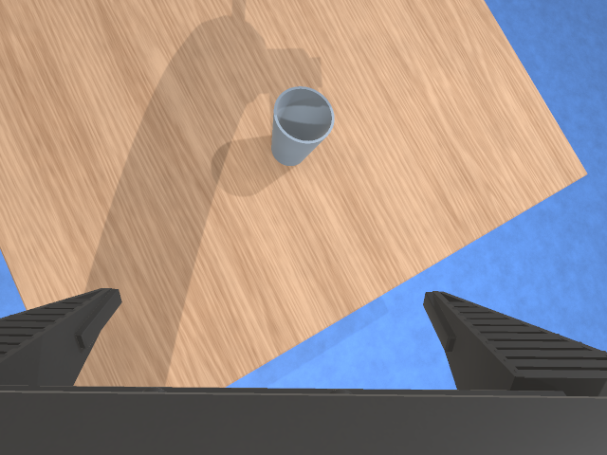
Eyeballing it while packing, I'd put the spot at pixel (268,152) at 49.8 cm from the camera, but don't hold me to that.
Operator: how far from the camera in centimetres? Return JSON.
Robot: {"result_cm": 46.7}
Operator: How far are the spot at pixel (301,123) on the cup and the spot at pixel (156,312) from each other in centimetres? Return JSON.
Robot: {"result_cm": 28.5}
